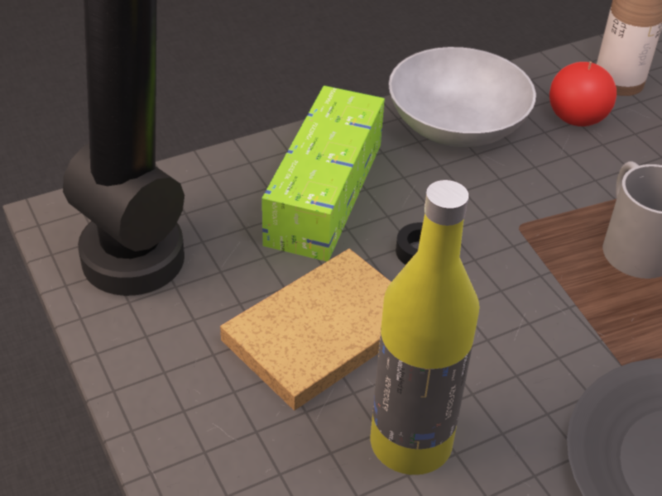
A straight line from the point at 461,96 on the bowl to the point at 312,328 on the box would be 17.9 in long.
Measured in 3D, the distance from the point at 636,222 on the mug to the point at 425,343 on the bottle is 14.8 in.
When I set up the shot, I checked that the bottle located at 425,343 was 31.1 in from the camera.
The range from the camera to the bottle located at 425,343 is 31.1 in.
